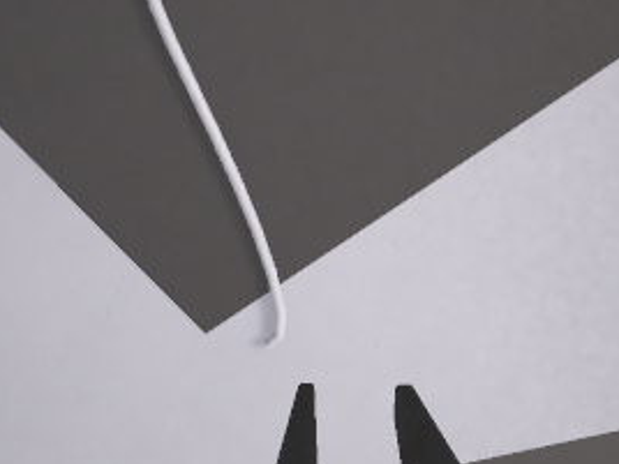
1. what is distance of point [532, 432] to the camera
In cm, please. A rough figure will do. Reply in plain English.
Depth: 42 cm.
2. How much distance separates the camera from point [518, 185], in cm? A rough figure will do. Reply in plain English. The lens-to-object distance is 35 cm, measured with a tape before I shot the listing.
You said it's 35 cm.
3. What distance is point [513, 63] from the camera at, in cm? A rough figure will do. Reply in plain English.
32 cm.
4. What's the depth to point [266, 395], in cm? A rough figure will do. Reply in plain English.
The depth is 40 cm.
